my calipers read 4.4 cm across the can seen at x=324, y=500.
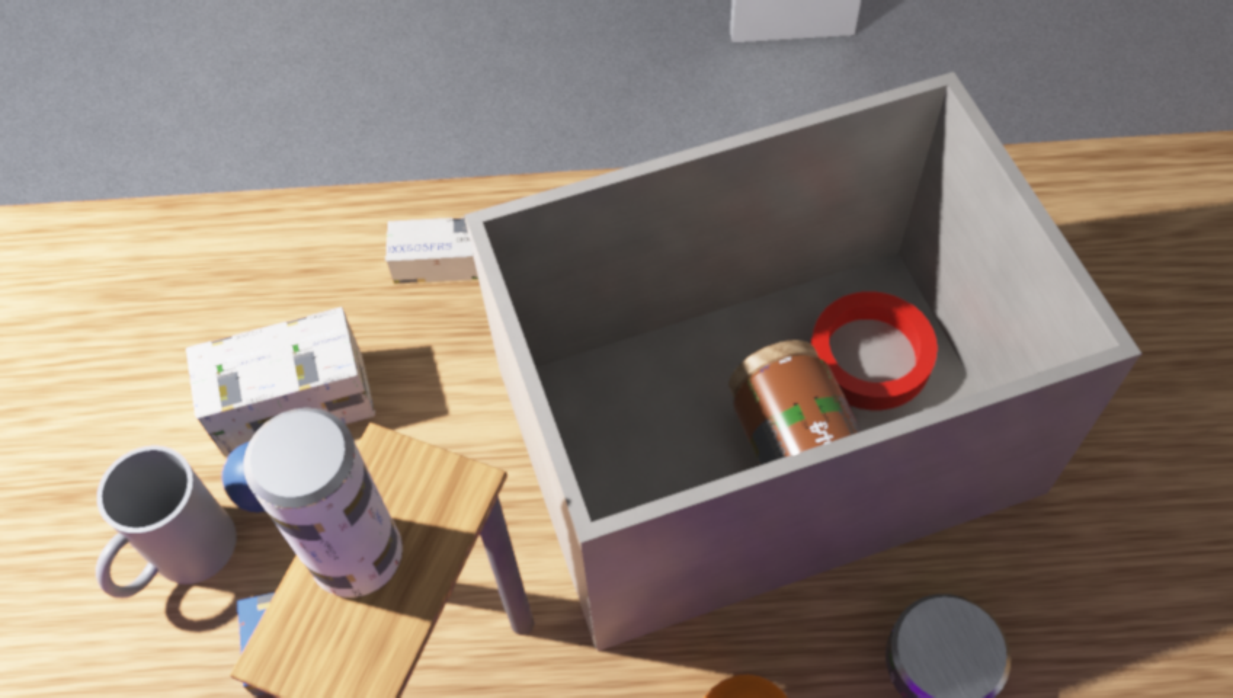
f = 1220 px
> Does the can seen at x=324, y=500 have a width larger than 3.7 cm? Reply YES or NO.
YES
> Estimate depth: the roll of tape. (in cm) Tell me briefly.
Along the camera's viewing axis, the roll of tape is 89.8 cm out.
